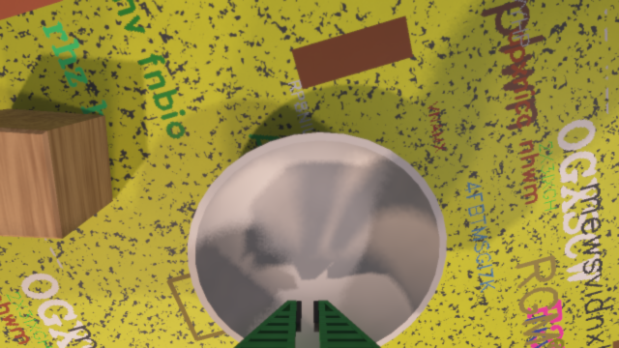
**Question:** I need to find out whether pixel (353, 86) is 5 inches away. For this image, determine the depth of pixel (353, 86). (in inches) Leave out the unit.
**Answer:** 6

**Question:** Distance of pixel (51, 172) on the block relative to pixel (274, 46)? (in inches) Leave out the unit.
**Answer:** 4

